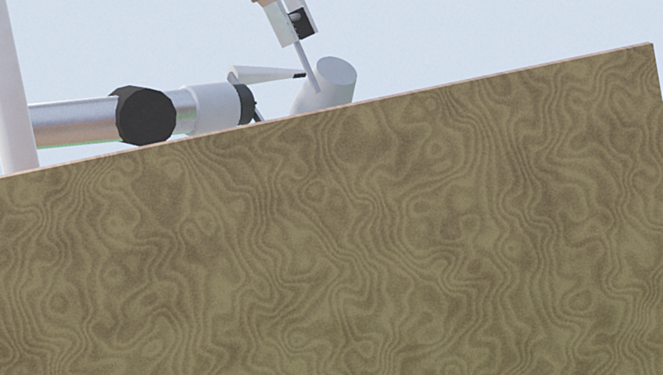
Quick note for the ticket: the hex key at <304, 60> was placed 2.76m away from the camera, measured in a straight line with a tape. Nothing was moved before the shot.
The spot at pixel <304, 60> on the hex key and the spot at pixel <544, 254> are 0.34m apart.
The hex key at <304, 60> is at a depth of 2.76m.
